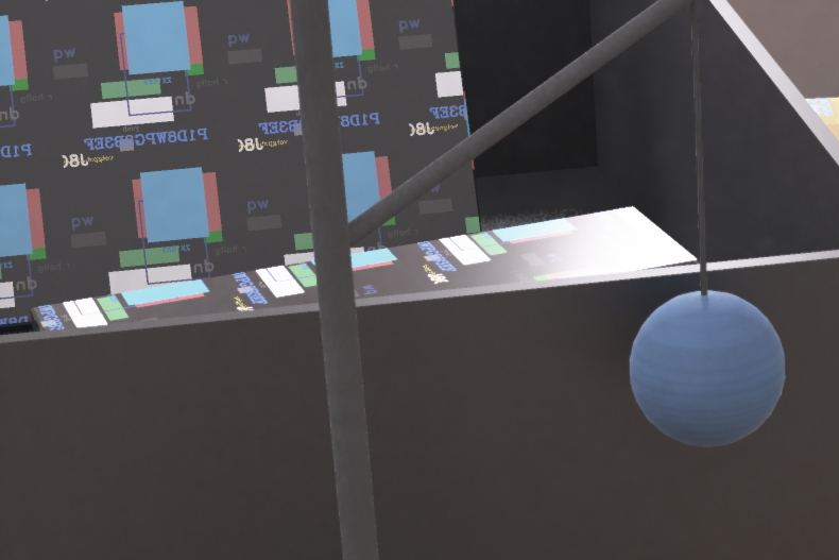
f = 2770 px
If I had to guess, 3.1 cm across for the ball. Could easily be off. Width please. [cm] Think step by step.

Distance ≈ 74.9 cm
Edge pixels: (630, 368), (784, 368)
Apparent size = 784 − 630 = 154 px
Physical size = distance × apparent size / focal length = 74.9 × 154 / 2770 = 4.2 cm
